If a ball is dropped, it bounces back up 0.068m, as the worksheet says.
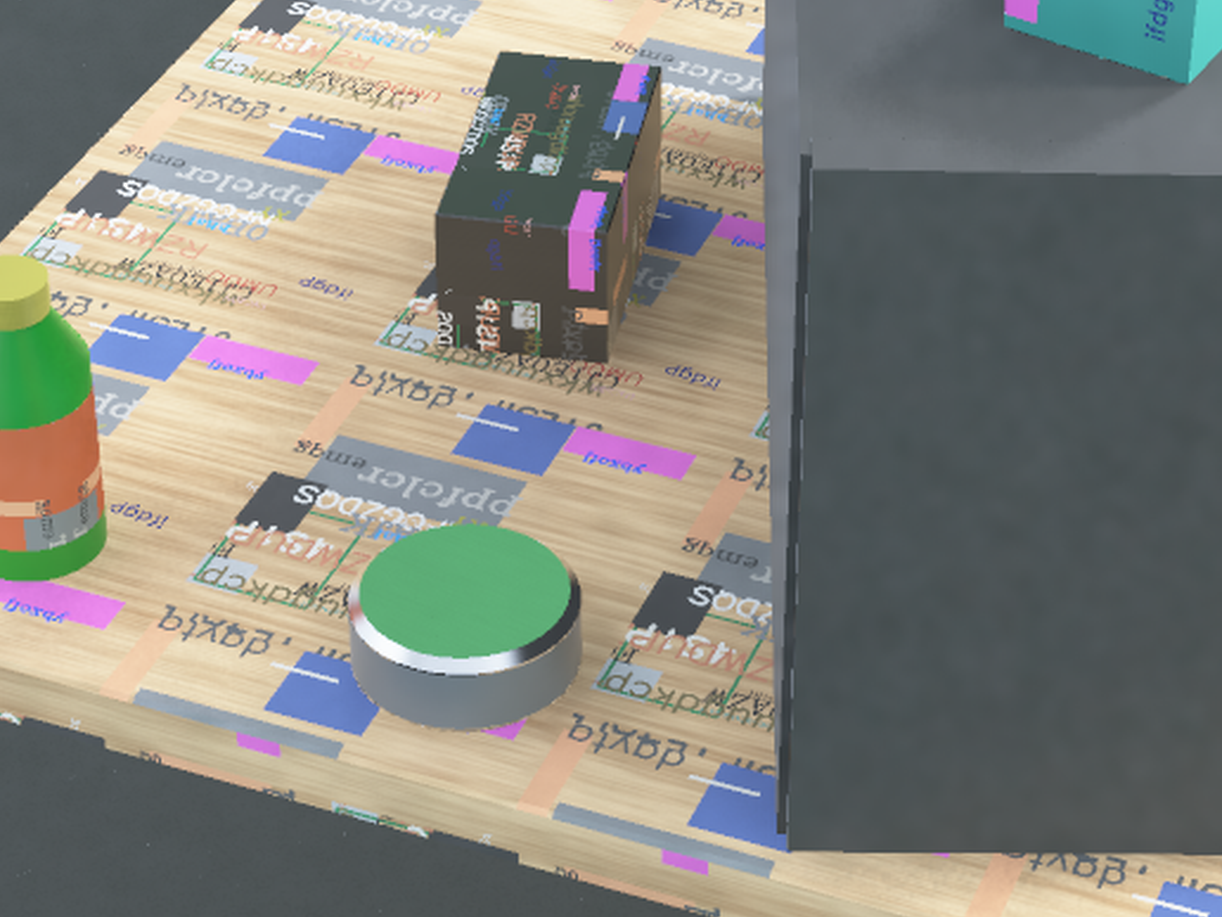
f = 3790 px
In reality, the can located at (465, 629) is 0.08m wide.
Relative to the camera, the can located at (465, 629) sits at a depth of 1.37m.
